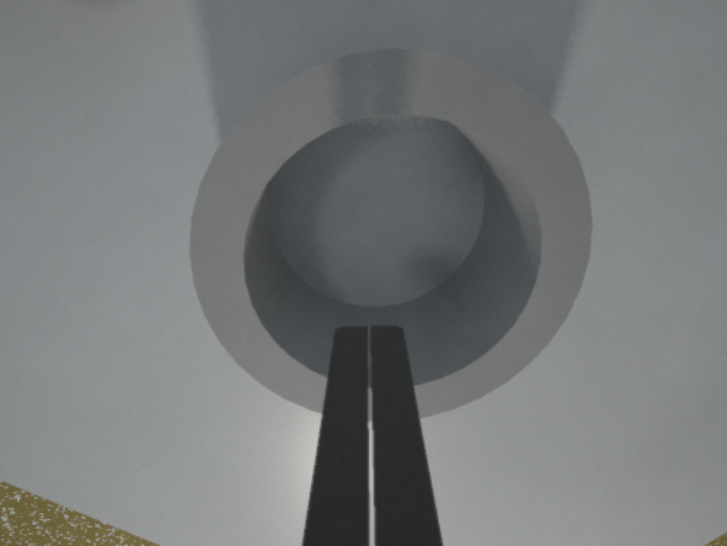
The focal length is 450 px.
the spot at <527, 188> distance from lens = 10.8 cm.
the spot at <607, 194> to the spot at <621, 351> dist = 7.3 cm.
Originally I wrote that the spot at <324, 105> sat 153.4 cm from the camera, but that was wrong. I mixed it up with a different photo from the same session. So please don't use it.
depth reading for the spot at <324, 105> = 9.6 cm.
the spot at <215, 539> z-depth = 22.7 cm.
